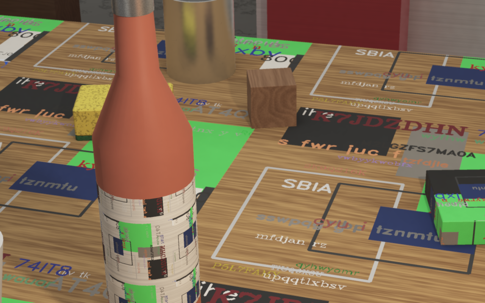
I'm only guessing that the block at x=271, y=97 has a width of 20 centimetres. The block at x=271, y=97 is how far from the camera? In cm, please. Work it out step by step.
Actual span ≈ 5.7 cm
Edges: (247, 99), (296, 96)
Span in the image = √((296 - 247)² + (99 - 96)²) = 49 px
Focal length ≈ 1020 px
Distance from the camera = focal length × actual span / span in the image = 1020 × 5.7 / 49 = 118.7 cm
